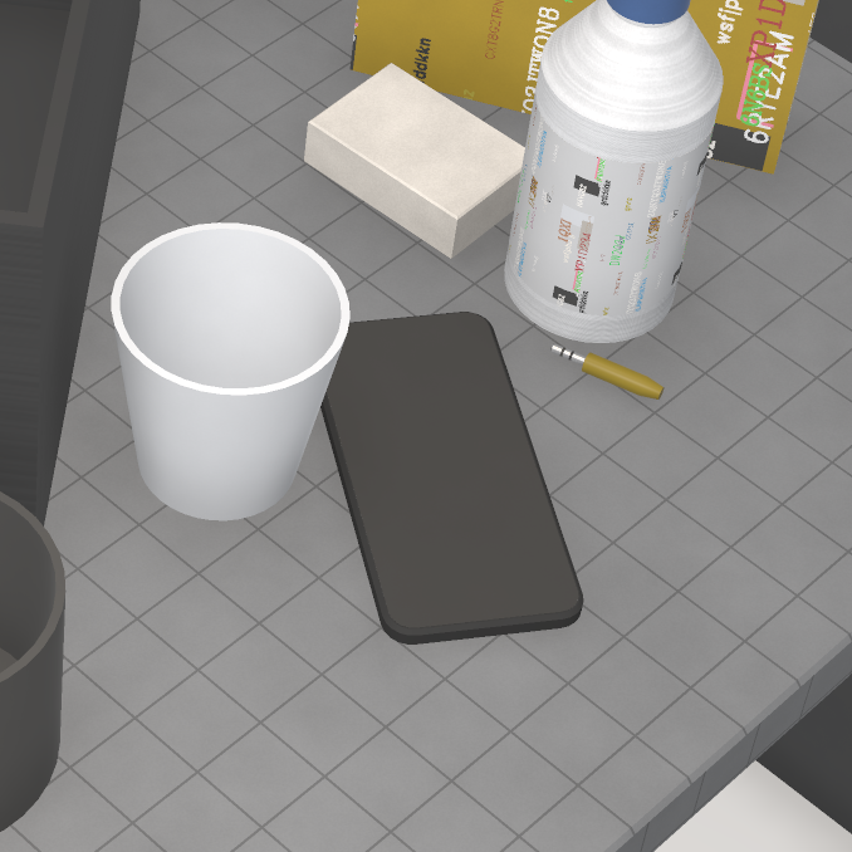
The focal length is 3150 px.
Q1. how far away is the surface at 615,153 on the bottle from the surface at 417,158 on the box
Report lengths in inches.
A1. 4.7 inches

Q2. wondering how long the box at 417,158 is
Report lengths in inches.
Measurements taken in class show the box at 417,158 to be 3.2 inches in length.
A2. 3.2 inches

